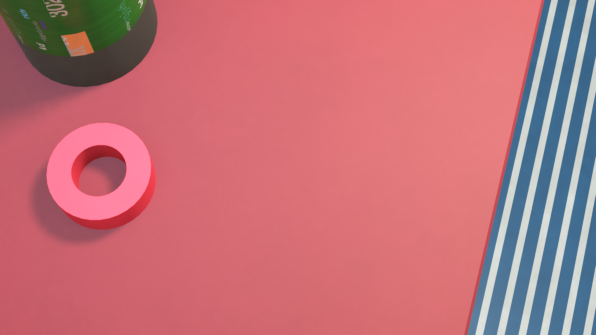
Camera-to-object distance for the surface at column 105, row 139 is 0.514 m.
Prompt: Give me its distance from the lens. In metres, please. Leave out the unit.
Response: 0.514

